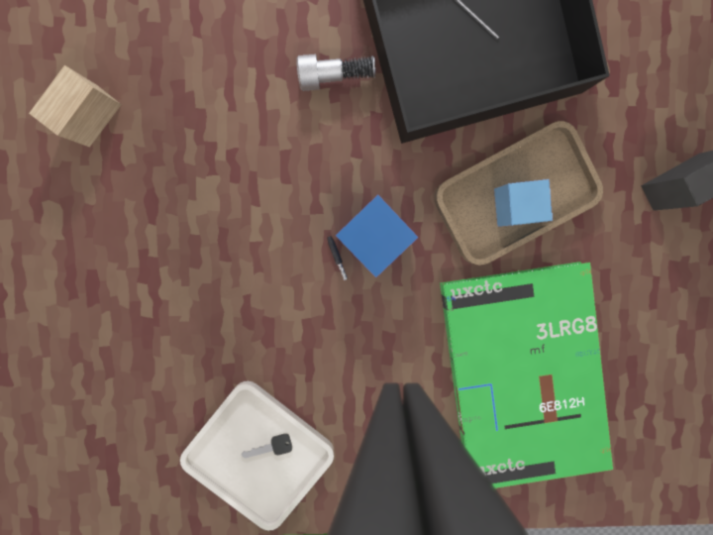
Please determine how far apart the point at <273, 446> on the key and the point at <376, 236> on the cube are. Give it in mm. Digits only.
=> 247
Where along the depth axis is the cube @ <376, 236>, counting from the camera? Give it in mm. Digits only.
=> 372
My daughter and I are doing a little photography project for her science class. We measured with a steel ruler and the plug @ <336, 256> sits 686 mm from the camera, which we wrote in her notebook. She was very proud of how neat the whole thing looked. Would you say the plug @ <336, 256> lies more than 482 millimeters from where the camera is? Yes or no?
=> Yes.
